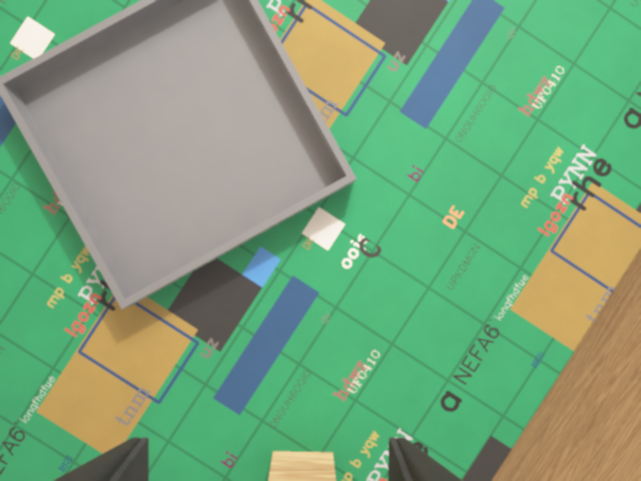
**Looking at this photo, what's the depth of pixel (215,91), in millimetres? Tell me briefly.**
The depth is 260 mm.

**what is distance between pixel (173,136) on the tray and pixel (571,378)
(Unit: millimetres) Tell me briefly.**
It comes to 1208 mm.

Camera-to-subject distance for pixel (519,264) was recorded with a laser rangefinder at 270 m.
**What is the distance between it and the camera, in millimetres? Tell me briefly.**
Roughly 268 mm. The 270 m figure must have the wrong number or unit.

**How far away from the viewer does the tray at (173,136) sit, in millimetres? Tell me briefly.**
That's 260 mm.

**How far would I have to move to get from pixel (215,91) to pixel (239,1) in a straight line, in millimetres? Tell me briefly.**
I get 49 mm.

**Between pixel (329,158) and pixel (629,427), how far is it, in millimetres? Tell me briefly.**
About 1282 mm.

